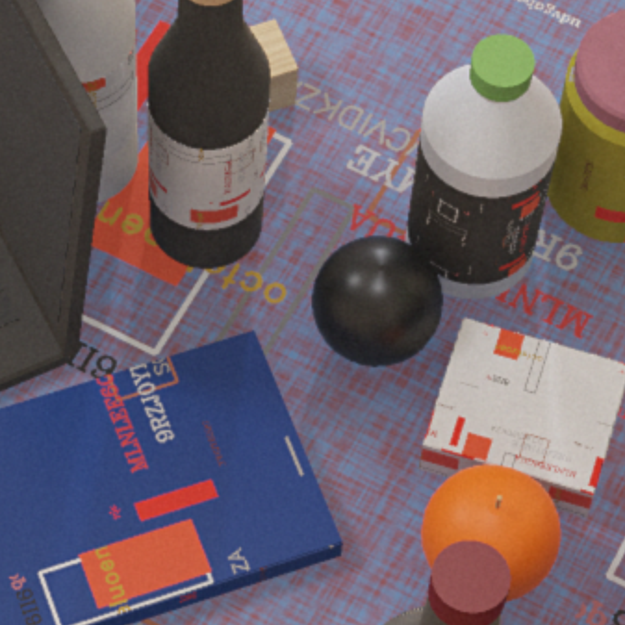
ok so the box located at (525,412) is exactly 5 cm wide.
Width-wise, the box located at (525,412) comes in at 5 cm.
